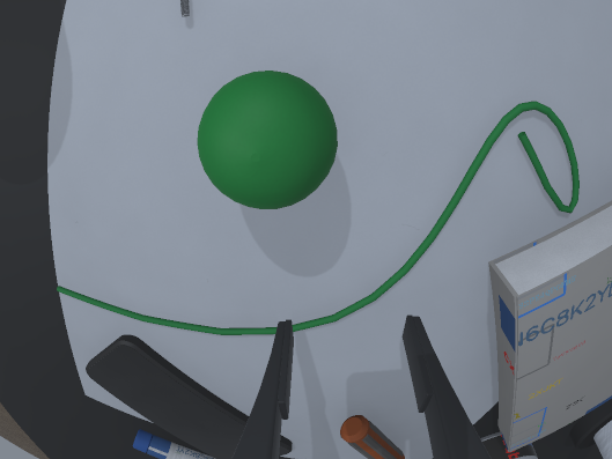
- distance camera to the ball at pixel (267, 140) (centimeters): 7
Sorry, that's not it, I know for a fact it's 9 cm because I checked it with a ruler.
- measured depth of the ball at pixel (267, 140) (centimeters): 9
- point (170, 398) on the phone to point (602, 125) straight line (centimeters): 33
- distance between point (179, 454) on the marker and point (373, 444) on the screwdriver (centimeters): 19
